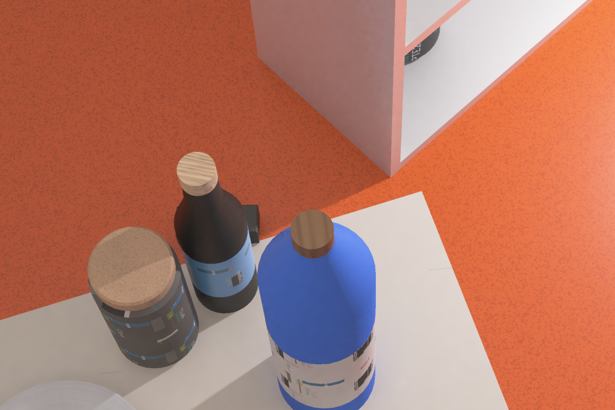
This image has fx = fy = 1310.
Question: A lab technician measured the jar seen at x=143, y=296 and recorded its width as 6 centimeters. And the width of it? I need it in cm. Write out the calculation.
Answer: Physical size = 6.0 cm (given)
So the width is 6.0 cm.
